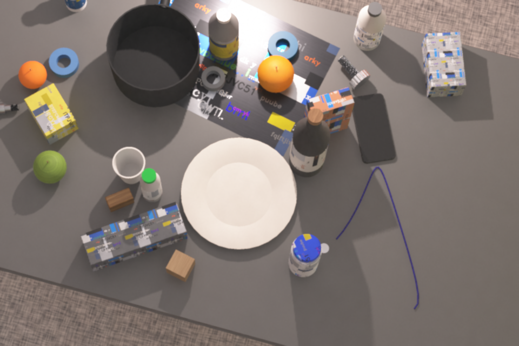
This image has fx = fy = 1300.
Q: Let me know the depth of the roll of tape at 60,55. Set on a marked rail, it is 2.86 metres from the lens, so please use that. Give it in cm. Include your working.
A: Distance from the camera ≈ 286.0 cm, as given
There's nothing to calculate: the depth is 286.0 cm.
